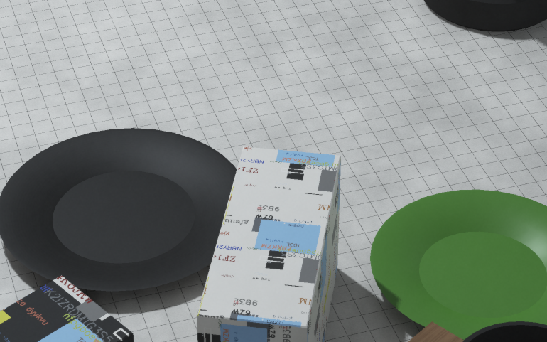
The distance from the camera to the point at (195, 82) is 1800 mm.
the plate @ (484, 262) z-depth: 1552 mm
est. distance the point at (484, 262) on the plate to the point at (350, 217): 149 mm
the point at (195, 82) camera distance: 1800 mm
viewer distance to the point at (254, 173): 1445 mm
